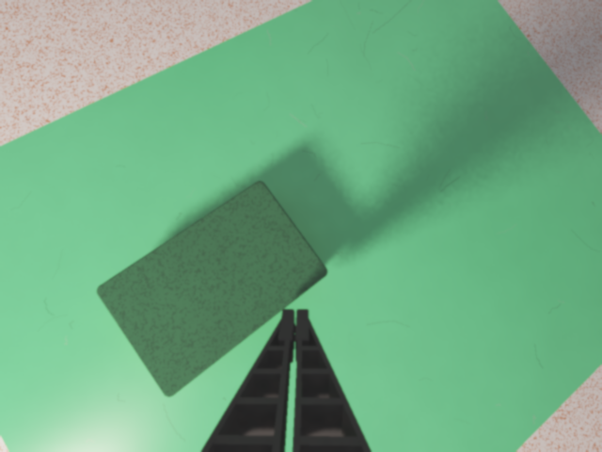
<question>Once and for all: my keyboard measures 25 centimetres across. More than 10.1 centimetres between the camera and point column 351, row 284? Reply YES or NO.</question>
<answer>YES</answer>
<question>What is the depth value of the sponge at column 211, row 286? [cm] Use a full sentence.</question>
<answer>Along the camera's viewing axis, the sponge at column 211, row 286 is 11.7 centimetres out.</answer>
